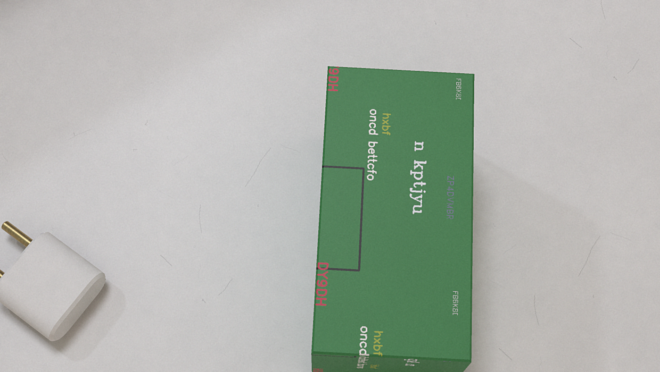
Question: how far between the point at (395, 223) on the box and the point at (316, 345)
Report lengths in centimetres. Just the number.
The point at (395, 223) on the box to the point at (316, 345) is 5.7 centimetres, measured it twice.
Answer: 5.7

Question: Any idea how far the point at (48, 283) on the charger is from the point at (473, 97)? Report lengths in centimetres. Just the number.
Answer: 20.1

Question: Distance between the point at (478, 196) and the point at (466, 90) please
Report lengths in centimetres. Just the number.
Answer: 8.2

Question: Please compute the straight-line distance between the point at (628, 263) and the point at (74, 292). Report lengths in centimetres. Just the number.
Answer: 25.1

